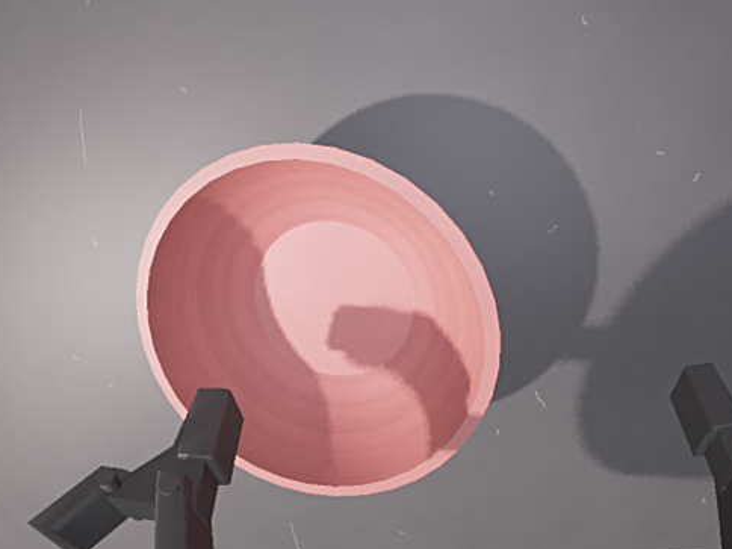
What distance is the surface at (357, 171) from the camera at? Roughly 9.3cm.
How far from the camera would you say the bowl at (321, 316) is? Roughly 13.3cm.
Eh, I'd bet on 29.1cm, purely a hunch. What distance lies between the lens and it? Roughly 13.3cm.
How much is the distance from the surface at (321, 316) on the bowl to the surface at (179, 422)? Roughly 7.1cm.
